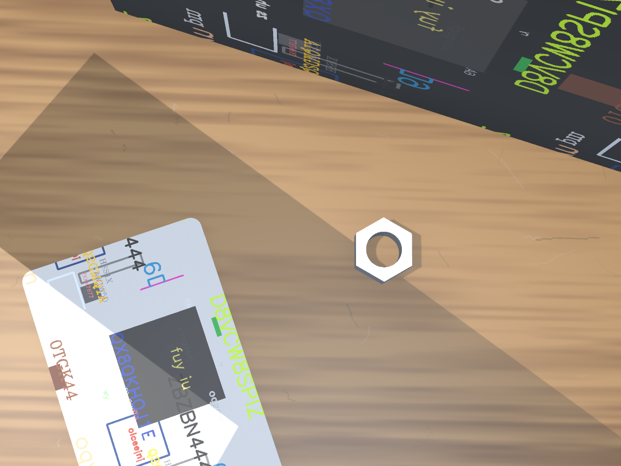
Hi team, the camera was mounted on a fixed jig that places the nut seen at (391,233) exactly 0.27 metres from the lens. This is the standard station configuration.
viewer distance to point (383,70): 0.261 metres.
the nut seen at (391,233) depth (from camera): 0.27 metres.
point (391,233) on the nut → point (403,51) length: 0.049 metres.
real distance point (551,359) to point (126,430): 0.109 metres.
